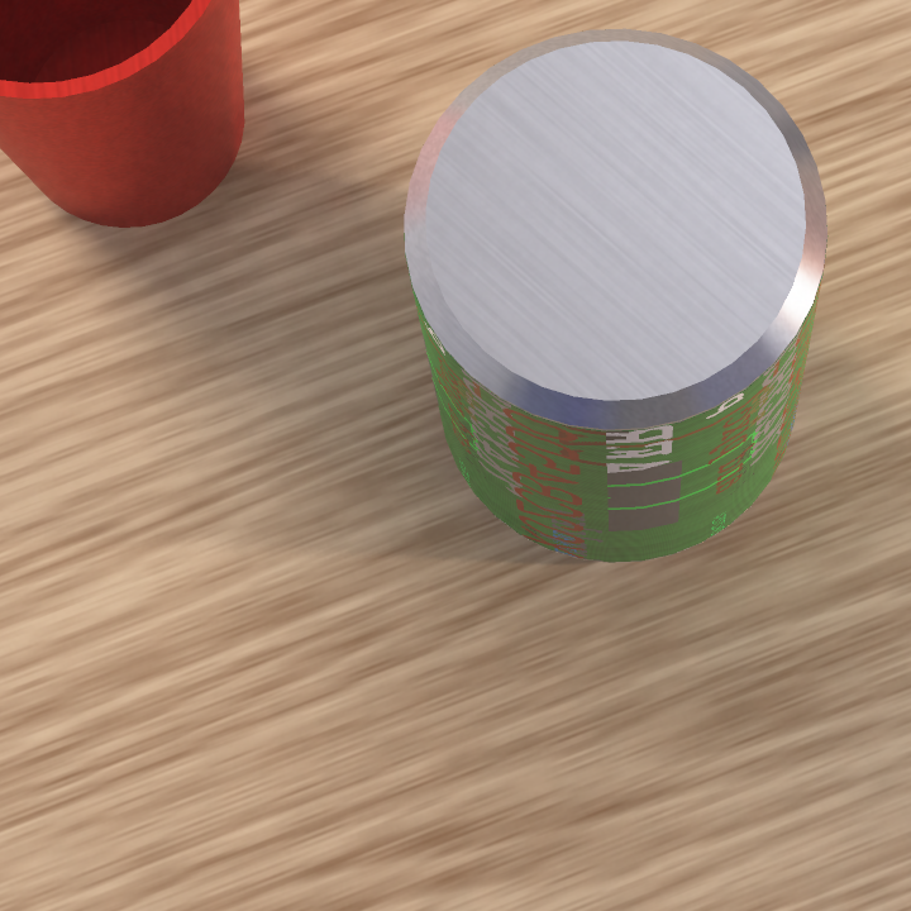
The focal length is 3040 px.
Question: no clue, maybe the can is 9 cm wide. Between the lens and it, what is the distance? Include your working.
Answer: Actual size ≈ 7.2 cm
Edge pixels: (422, 336), (826, 250)
Size in pixels = √((826 - 422)² + (336 - 250)²) = 413 px
Depth = focal length × actual size / size in pixels = 3040 × 7.2 / 413 = 53.0 cm
